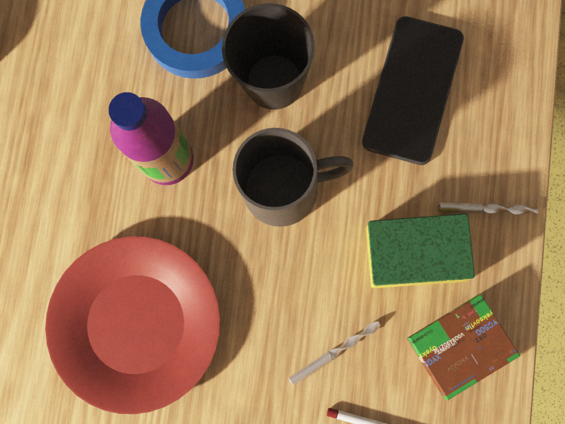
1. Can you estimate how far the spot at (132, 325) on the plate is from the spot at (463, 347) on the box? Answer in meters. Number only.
0.331
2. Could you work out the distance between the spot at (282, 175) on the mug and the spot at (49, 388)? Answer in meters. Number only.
0.322
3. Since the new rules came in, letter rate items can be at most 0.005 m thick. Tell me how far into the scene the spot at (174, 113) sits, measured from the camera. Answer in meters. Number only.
0.854
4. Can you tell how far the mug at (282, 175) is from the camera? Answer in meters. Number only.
0.833
